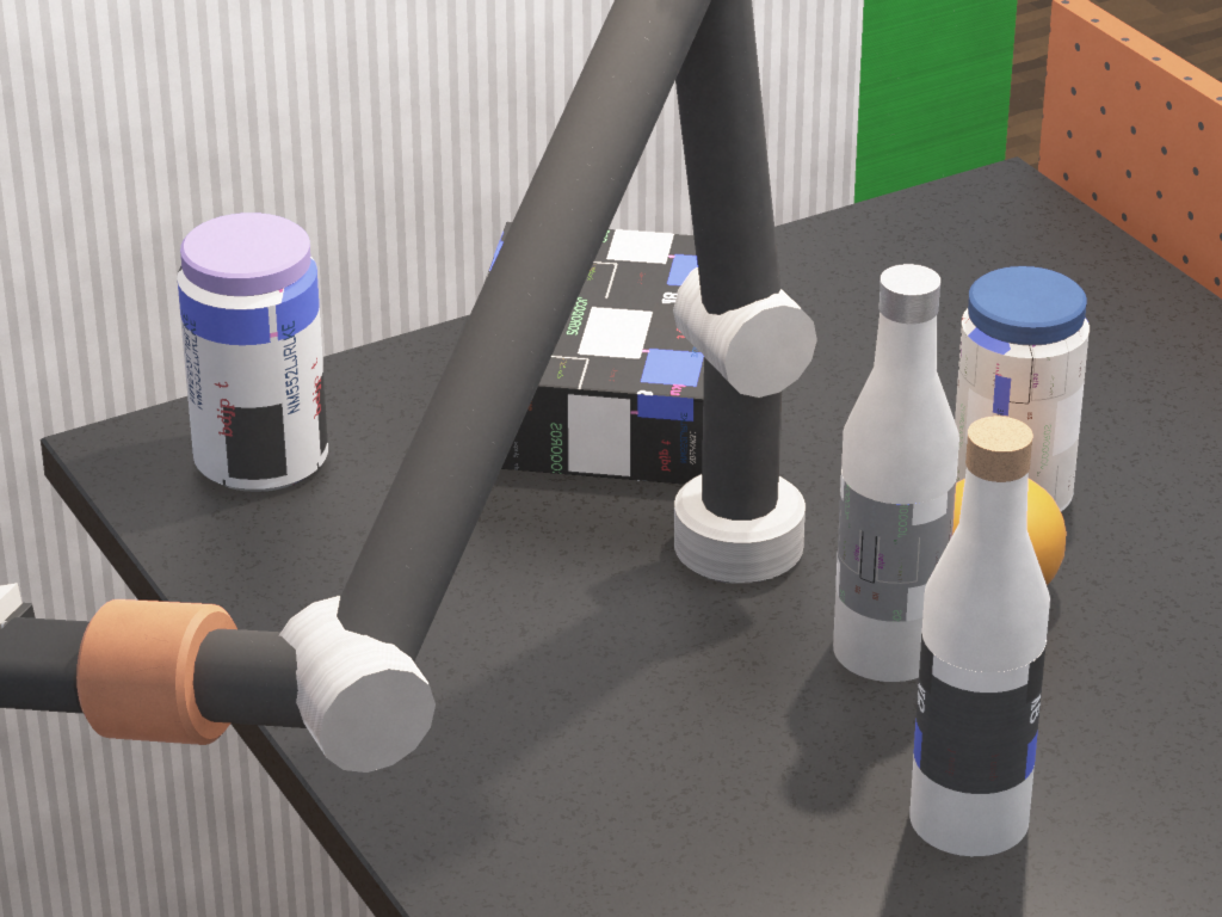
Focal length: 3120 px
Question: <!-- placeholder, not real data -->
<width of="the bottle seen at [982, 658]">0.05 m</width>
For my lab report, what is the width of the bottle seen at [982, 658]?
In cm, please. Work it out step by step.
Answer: Distance from the camera ~ 149.4 cm
Endpoints: (922, 630), (1046, 641)
Size in the image = sqrt((1046 - 922)**2 + (641 - 630)**2) = 124 px
True size = distance from the camera * size in the image / focal length = 149.4 * 124 / 3120 = 5.9 cm
